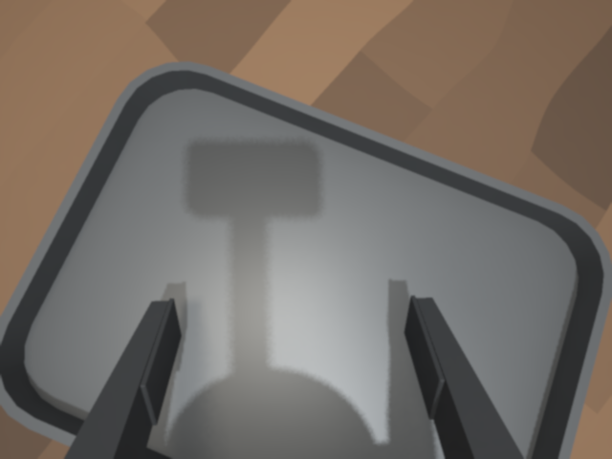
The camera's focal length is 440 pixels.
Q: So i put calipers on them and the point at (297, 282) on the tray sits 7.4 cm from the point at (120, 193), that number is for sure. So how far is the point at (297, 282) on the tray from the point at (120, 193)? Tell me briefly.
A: 7.4 cm
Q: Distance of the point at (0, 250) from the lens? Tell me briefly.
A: That's 16.1 cm.
